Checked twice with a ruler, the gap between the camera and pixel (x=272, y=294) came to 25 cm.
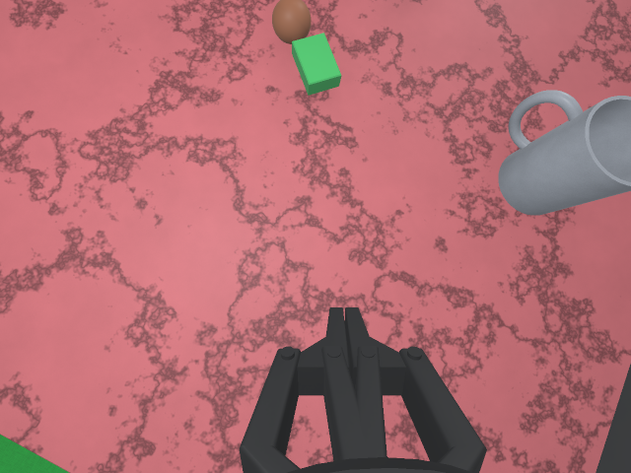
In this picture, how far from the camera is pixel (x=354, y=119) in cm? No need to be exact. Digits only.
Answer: 28
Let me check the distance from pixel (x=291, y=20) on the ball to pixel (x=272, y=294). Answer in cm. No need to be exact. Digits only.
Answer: 23
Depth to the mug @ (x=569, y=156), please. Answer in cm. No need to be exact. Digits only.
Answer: 21
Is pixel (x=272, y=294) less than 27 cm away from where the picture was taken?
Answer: Yes.
